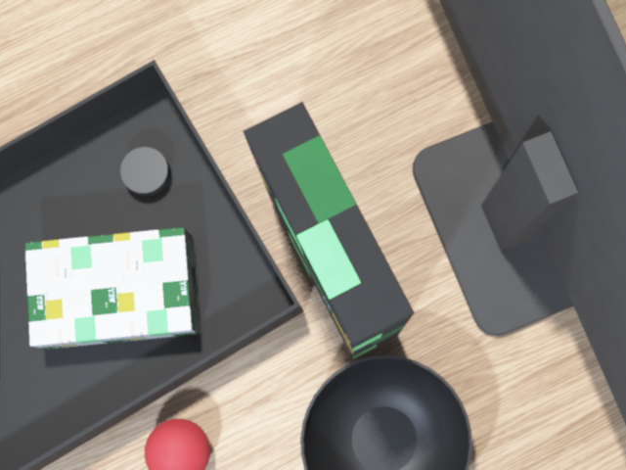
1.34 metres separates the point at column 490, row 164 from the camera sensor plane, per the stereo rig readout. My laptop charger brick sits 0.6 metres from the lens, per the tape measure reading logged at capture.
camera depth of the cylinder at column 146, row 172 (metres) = 1.33
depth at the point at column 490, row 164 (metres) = 1.34
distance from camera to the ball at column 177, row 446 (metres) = 1.23
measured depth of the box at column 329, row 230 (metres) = 0.99
